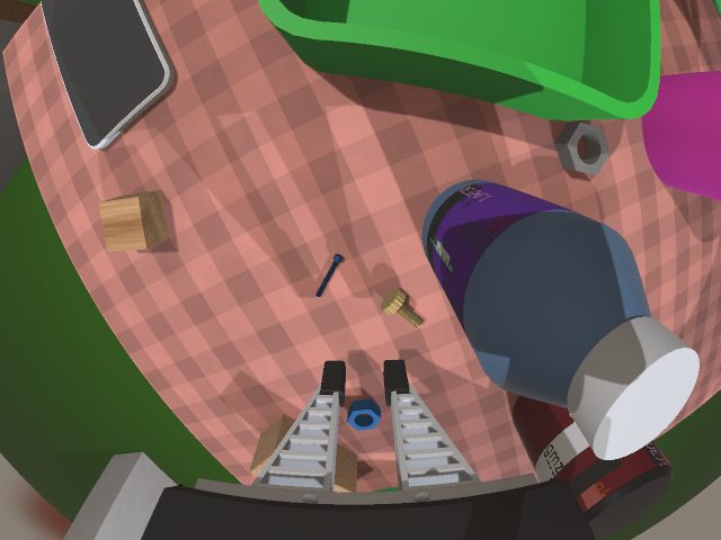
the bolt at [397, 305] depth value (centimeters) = 17.1
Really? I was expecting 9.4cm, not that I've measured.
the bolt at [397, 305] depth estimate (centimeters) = 17.1
